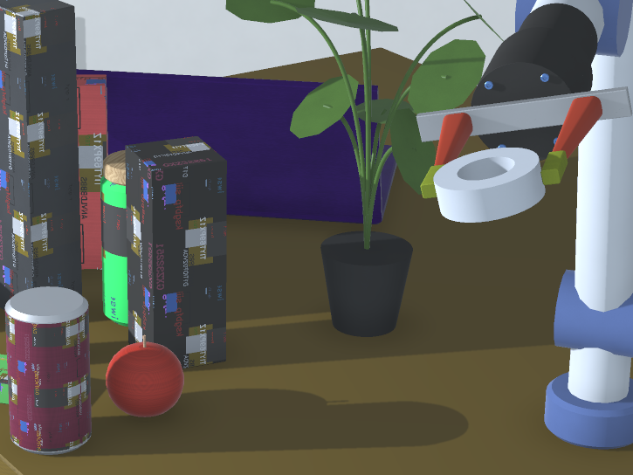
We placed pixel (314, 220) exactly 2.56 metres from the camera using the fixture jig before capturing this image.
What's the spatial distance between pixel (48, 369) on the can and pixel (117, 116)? Straight line: 0.6 metres.
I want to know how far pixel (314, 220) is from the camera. It's 2.56 metres, as stated.
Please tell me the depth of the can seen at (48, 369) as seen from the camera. The camera is 1.91 metres from the can seen at (48, 369).
